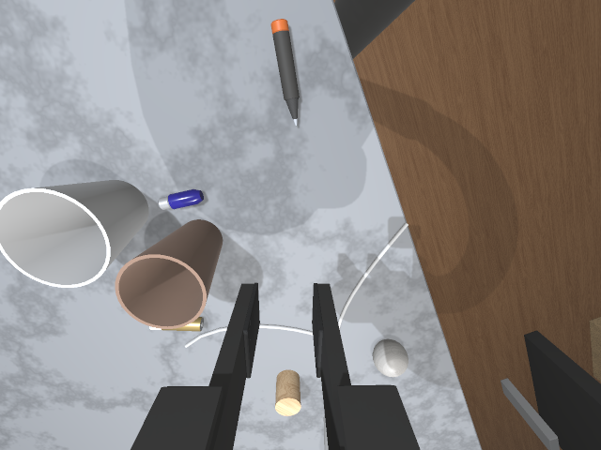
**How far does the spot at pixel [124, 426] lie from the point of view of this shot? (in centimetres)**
Estimated at 44.9 cm.

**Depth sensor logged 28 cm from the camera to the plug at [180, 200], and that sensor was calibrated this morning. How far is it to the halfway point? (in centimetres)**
That would be 14 cm.

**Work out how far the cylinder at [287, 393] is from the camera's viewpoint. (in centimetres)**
35.7 cm.

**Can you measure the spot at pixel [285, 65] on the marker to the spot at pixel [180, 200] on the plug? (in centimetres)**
It comes to 16.4 cm.

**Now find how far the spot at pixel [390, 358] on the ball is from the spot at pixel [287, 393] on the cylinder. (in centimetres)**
It comes to 13.9 cm.

